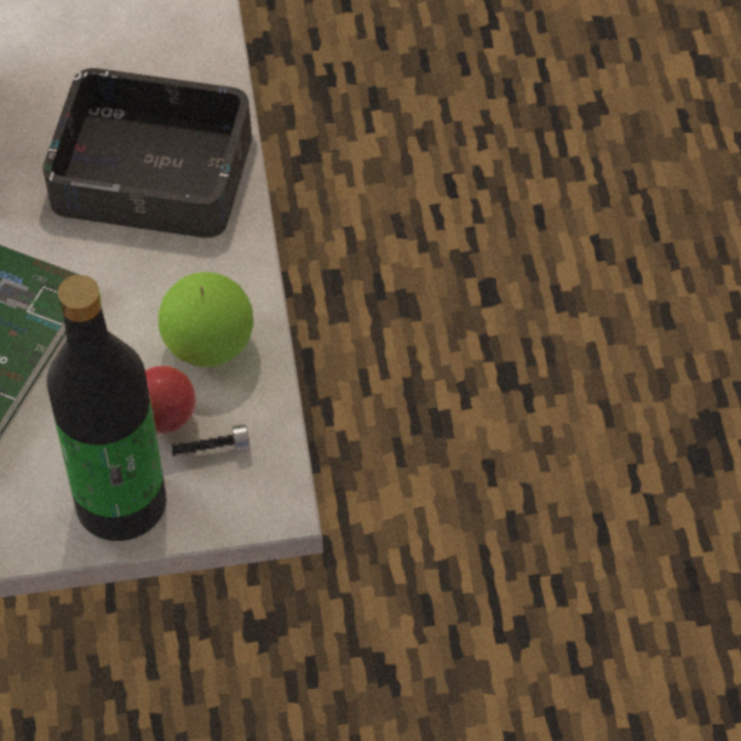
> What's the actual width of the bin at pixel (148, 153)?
0.17 metres.
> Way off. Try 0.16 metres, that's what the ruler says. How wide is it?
0.16 metres.
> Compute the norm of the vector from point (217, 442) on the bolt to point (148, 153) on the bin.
0.3 metres.
